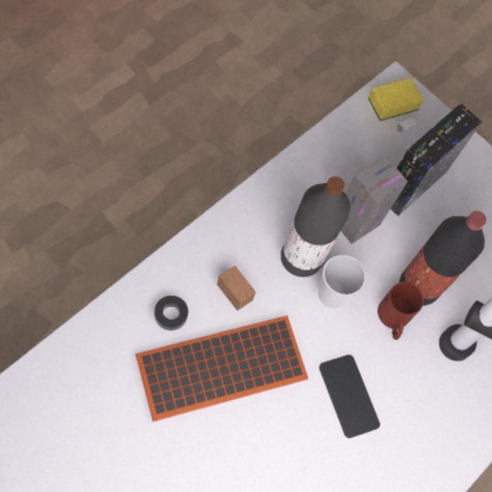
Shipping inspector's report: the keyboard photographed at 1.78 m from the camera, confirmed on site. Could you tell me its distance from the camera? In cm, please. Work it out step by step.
Distance from the camera = 178.0 cm (given)
There's nothing to calculate: the depth is 178.0 cm.
